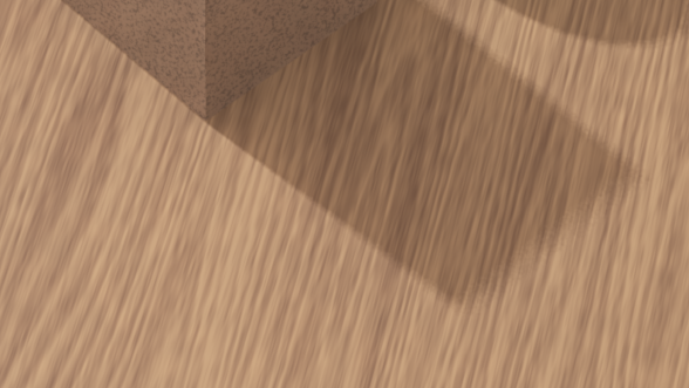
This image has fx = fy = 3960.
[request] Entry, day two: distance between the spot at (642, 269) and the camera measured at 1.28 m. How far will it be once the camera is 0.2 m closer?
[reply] 1.08 m
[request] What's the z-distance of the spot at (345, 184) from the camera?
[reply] 1.3 m
